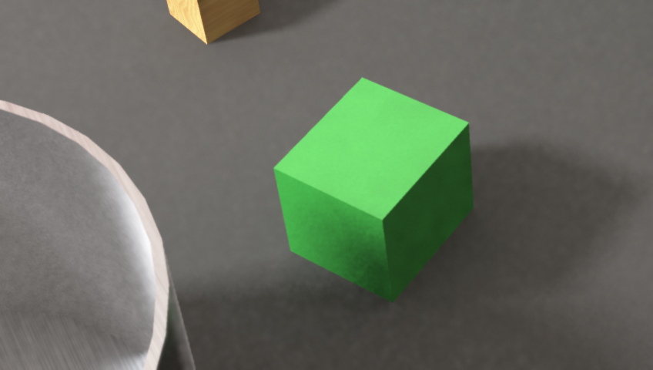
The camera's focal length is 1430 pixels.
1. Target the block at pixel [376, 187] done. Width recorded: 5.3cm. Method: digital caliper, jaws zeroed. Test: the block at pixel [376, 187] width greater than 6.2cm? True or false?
False
